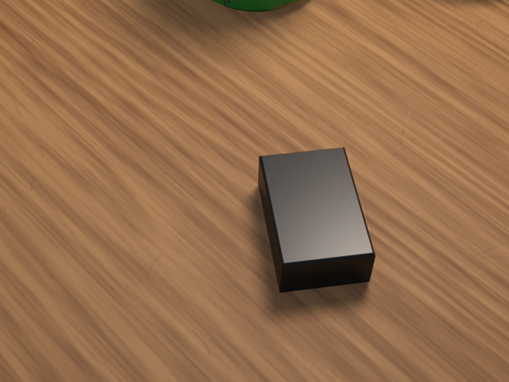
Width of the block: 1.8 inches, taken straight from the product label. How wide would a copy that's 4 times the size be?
7.2 inches
